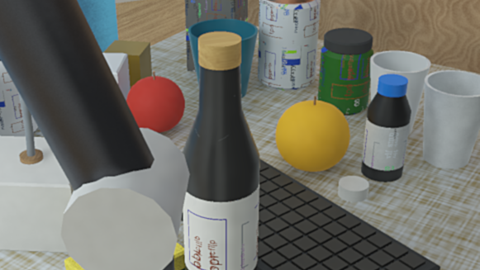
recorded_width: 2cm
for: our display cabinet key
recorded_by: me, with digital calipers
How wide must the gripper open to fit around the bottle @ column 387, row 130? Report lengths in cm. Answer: about 4.3cm
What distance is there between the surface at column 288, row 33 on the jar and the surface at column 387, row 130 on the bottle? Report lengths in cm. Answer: about 25.2cm
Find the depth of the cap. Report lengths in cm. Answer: about 73.5cm
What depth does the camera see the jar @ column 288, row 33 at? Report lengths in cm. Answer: about 93.3cm
